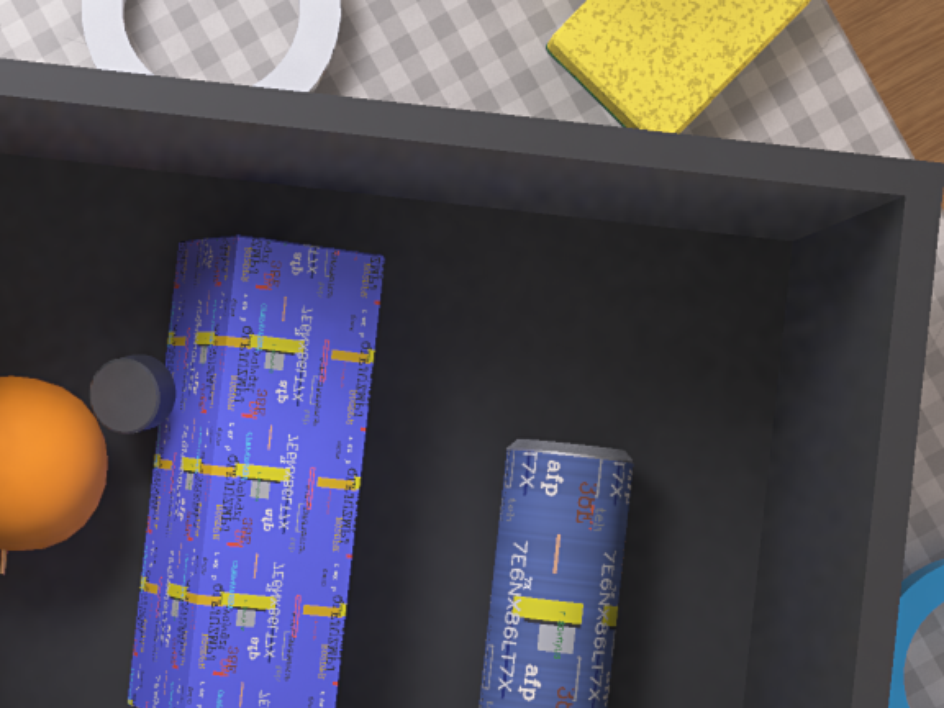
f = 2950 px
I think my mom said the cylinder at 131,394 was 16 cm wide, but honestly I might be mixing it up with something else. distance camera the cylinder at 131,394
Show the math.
Real span: about 3.5 cm
Edge pixels: (91, 404), (173, 383)
Apparent span = sqrt((173 - 91)^2 + (404 - 383)^2) = 85 px
Depth = focal length * real span / apparent span = 2950 * 3.5 / 85 = 121.5 cm
